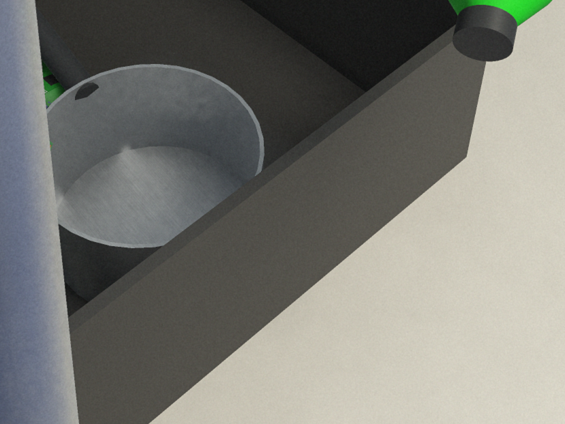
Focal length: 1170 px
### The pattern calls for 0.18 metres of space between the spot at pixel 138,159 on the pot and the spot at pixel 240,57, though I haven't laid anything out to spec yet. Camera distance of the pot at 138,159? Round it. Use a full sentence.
The camera is separated from the pot at 138,159 by 0.95 metres.

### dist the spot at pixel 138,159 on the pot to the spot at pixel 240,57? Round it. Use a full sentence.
Between the spot at pixel 138,159 on the pot and the spot at pixel 240,57, the distance is 0.14 metres.

